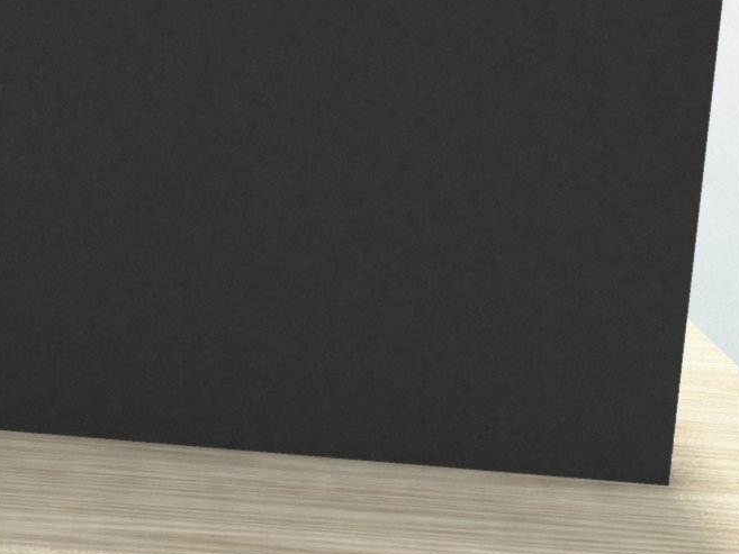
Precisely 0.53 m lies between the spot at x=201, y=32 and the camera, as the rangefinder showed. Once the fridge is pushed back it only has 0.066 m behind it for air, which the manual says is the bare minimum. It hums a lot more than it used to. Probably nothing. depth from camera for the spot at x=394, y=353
Approximately 0.542 m
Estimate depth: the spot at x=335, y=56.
Approximately 0.531 m
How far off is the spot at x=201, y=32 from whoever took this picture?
0.53 m
